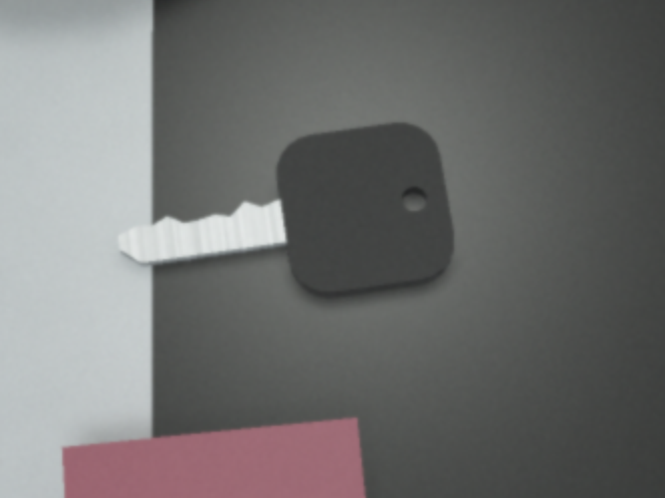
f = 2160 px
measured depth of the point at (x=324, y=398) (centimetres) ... 33
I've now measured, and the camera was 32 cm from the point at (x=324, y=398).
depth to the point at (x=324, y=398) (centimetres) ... 32
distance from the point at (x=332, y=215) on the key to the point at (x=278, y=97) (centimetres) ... 2
